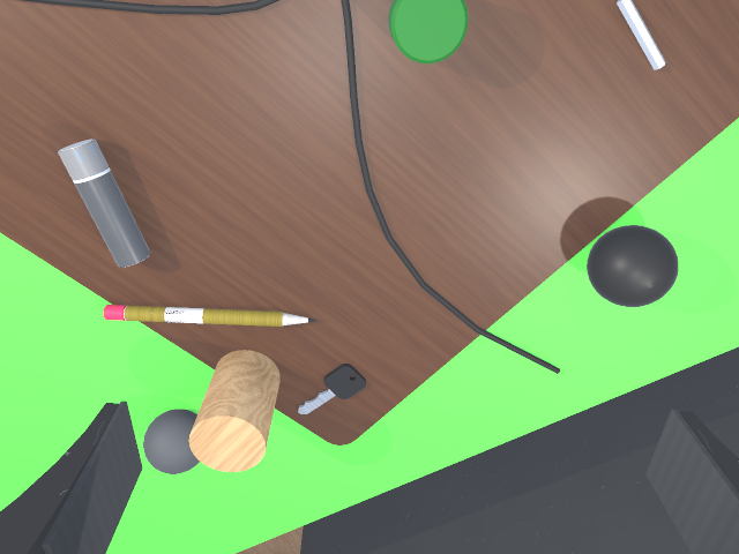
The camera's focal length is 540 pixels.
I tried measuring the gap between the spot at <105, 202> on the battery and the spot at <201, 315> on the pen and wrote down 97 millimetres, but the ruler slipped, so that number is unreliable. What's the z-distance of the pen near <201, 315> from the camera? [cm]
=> 31.4 cm
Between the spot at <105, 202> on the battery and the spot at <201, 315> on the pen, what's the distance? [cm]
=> 8.2 cm
